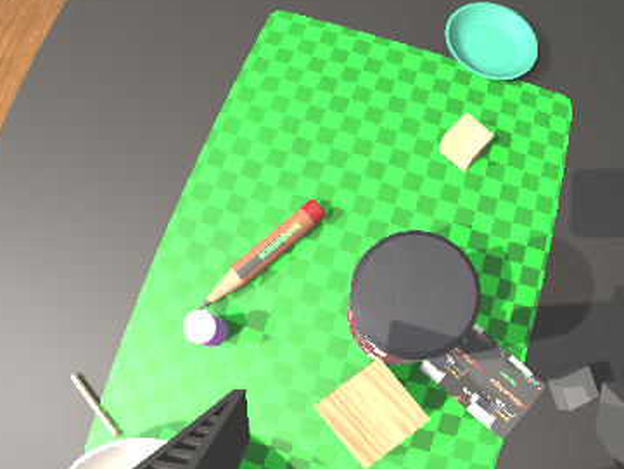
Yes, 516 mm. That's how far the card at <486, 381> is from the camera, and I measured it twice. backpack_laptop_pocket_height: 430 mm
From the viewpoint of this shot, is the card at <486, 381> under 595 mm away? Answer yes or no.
yes
